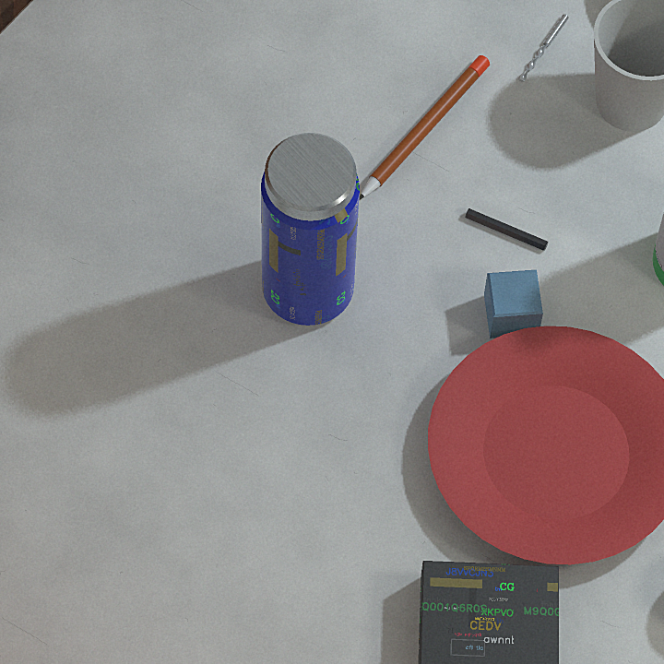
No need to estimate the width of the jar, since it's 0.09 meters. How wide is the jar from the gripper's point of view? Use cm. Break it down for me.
Real size ≈ 9.0 cm (from the question)
So the width is 9.0 cm.
